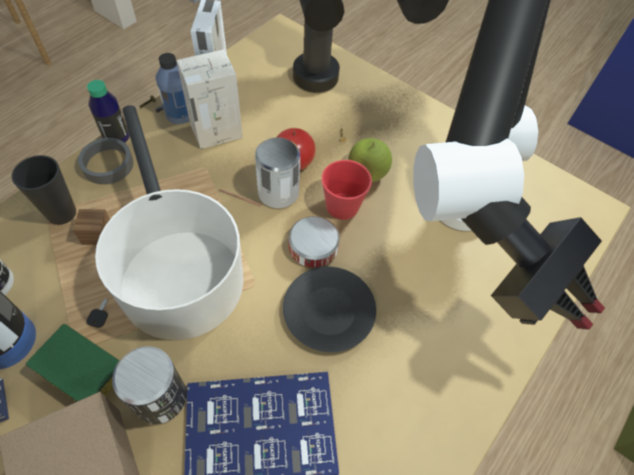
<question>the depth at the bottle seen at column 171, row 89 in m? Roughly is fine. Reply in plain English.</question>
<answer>Measured from the camera, the bottle seen at column 171, row 89 is 0.95 metres away.</answer>
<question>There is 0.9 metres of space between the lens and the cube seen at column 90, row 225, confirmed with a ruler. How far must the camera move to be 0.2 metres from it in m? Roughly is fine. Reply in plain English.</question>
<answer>That would be 0.7 metres.</answer>
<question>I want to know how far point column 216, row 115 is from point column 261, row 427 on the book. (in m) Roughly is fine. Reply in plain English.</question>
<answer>The vector from point column 261, row 427 on the book to point column 216, row 115 has a length of 0.58 metres.</answer>
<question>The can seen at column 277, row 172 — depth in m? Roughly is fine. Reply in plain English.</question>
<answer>The can seen at column 277, row 172 is at a depth of 0.9 metres.</answer>
